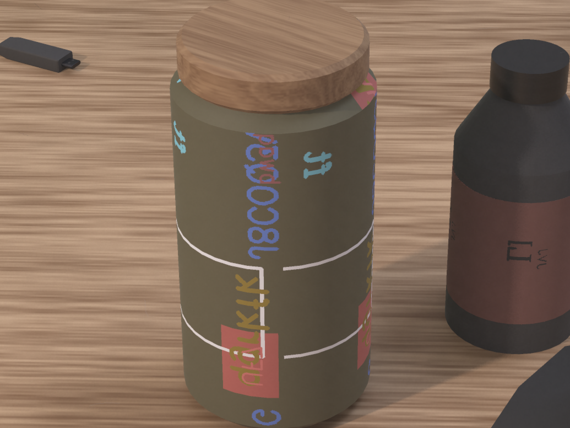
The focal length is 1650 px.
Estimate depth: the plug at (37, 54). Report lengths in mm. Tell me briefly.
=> Maybe 893 mm.
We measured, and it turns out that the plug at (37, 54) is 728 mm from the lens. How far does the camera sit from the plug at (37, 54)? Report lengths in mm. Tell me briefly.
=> You said it's 728 mm.
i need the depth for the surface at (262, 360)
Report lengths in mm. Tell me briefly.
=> It's 496 mm away.
